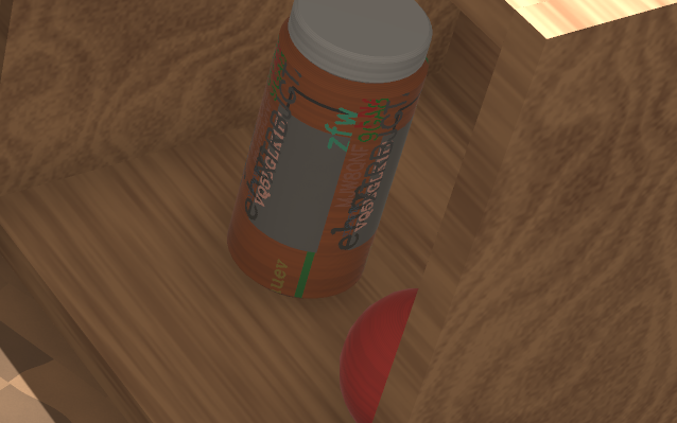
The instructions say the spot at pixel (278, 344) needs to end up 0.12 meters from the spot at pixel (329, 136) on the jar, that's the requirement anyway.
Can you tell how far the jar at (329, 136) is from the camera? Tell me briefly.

The jar at (329, 136) sits about 0.975 meters away.

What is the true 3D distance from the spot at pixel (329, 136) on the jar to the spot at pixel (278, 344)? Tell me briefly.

It's about 0.11 meters.

